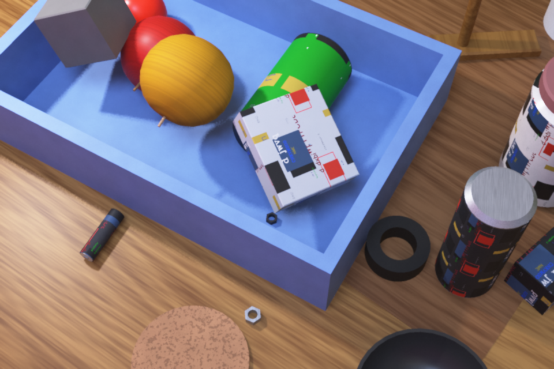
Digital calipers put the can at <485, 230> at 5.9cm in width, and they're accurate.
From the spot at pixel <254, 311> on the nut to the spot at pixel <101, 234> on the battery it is 17.4cm.
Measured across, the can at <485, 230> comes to 5.9cm.
